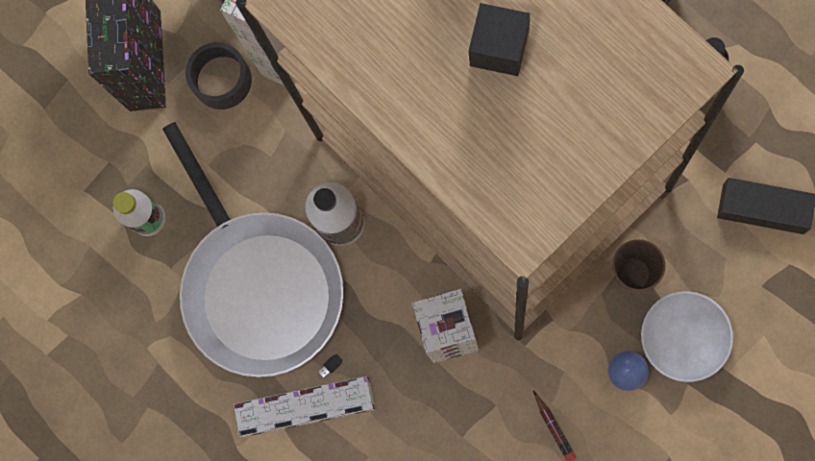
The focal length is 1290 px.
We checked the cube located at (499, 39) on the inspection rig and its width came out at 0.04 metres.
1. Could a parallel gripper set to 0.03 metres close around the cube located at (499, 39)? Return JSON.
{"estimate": false}
